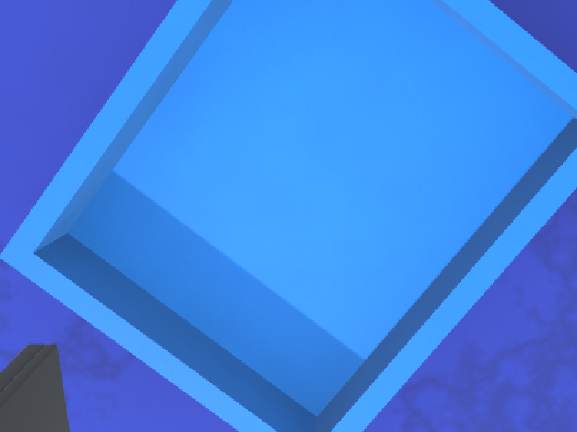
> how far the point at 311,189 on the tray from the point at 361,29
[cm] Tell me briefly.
approx 5.1 centimeters
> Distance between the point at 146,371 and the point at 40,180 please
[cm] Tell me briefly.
Approximately 7.2 centimeters.
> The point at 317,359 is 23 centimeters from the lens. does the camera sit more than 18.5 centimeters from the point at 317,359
Yes.
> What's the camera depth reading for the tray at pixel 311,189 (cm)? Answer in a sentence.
The depth is 21.9 centimeters.
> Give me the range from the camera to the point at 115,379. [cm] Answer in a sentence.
That's 24.2 centimeters.
